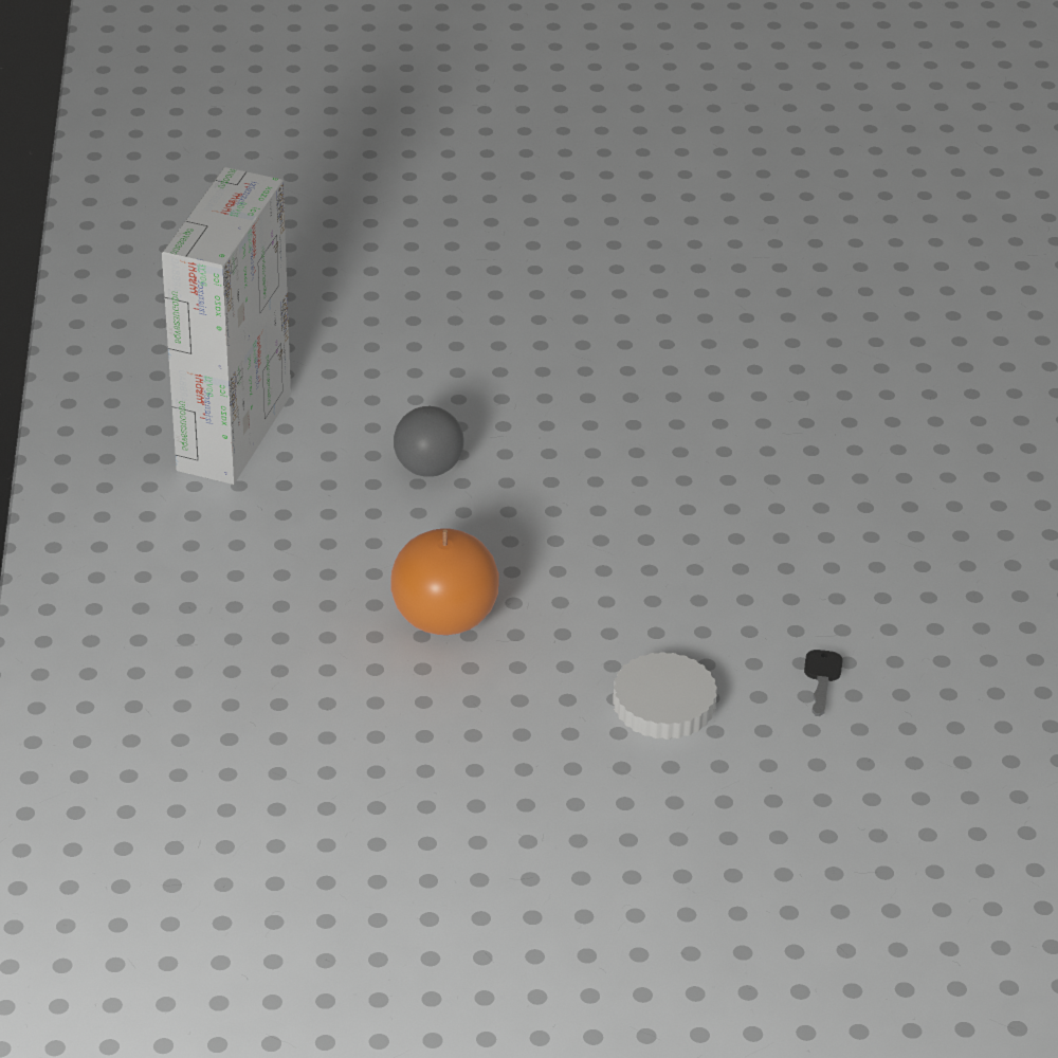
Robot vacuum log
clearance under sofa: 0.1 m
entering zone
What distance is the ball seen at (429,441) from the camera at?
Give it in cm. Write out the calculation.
True size ≈ 4.1 cm
Edges: (394, 441), (462, 441)
Size in the image = 462 − 394 = 68 px
Focal length ≈ 3150 px
Distance from the camera = focal length × true size / size in the image = 3150 × 4.1 / 68 = 189.9 cm
